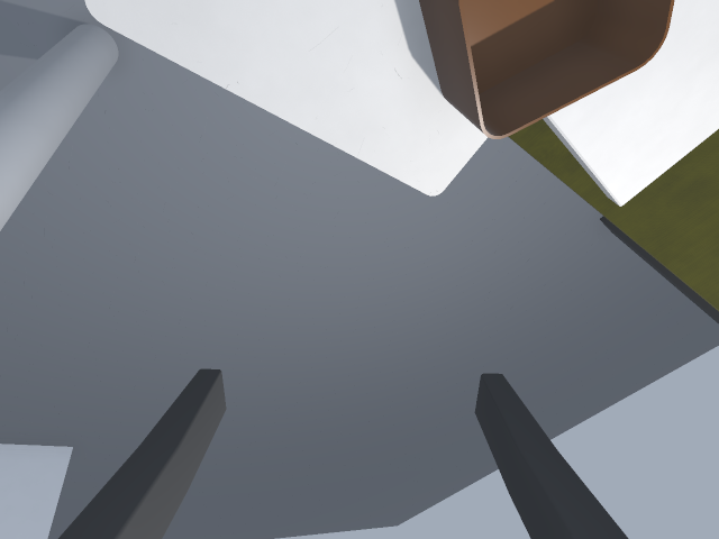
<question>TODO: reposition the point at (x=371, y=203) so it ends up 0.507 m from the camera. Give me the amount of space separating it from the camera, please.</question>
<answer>1.362 m</answer>
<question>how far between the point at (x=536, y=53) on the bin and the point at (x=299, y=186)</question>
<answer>0.996 m</answer>
